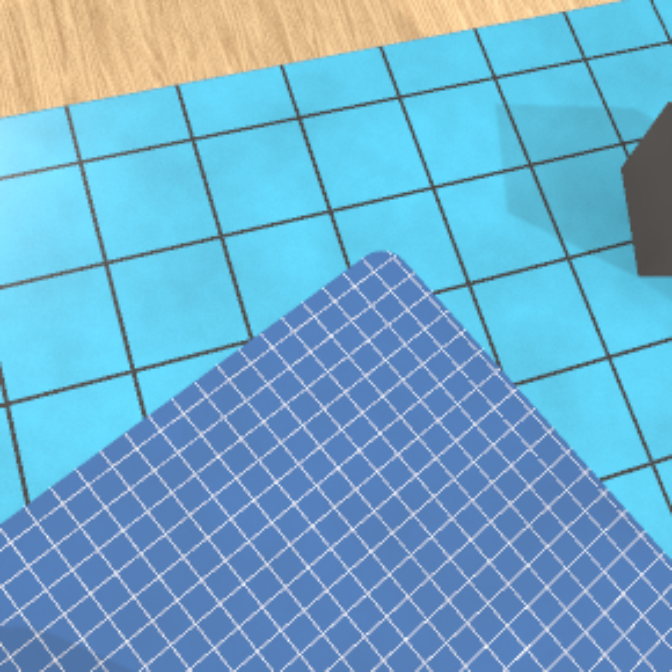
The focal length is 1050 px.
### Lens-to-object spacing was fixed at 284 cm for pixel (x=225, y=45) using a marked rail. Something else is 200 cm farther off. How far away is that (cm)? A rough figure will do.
484 cm.

